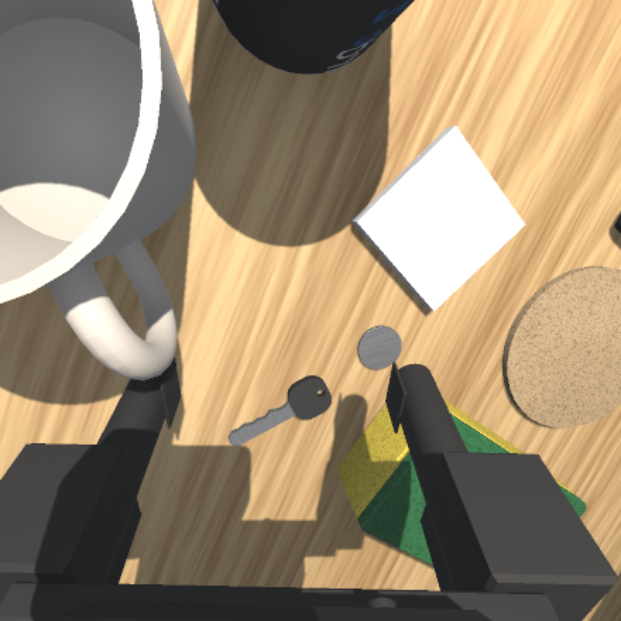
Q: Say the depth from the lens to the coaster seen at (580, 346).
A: 0.214 m
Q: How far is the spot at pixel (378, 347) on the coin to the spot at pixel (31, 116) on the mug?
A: 0.171 m
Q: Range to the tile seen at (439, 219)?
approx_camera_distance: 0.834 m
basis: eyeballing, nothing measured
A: 0.173 m
